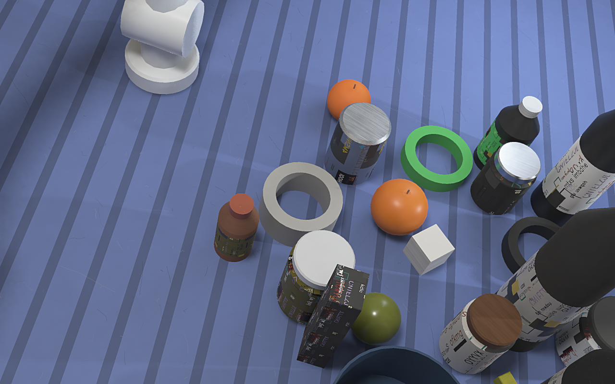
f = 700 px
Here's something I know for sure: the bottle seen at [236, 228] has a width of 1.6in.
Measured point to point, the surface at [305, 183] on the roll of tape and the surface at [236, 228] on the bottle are 5.4in apart.
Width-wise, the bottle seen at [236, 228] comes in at 1.6in.
